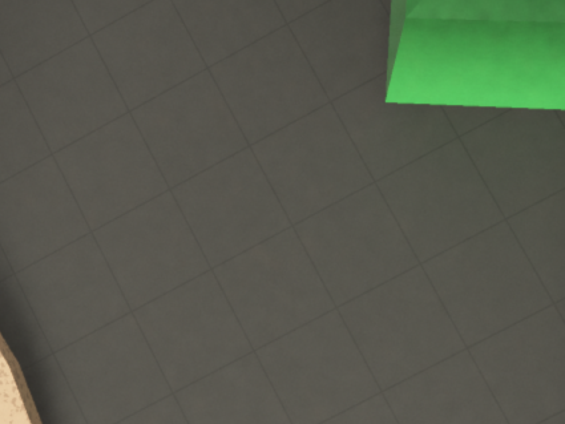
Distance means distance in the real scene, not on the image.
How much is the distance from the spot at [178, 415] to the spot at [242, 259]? 22 mm
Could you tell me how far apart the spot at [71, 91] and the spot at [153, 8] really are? 16 mm
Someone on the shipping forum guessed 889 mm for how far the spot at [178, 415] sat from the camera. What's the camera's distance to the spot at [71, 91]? 125 mm
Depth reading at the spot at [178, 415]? 120 mm
